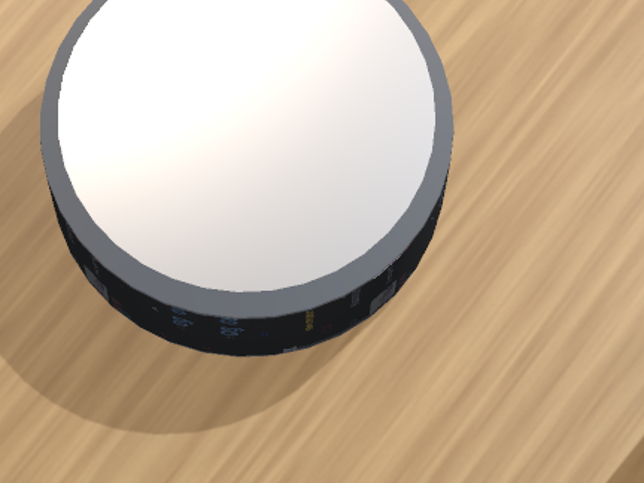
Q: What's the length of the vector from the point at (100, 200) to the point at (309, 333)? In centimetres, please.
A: ~5.1 cm.
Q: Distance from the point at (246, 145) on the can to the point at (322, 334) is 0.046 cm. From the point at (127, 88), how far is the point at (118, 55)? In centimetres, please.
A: ~0.8 cm.
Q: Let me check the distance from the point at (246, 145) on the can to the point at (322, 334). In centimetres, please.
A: That 0.046 cm doesn't fit this picture. I'd estimate 4.4 cm.
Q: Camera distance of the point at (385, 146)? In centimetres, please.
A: ~46.3 cm.
